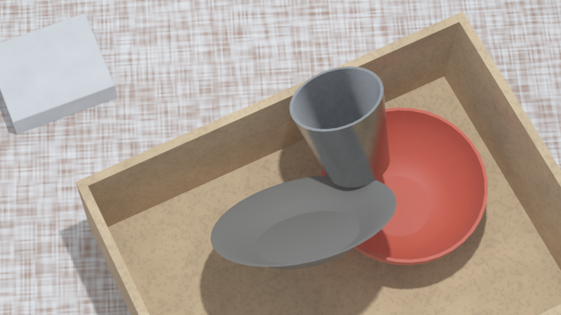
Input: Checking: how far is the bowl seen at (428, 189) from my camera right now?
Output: The depth is 1.4m.
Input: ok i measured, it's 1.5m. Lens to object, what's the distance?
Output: 1.5m, going by the figure you gave.
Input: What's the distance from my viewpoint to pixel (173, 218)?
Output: The depth is 1.5m.
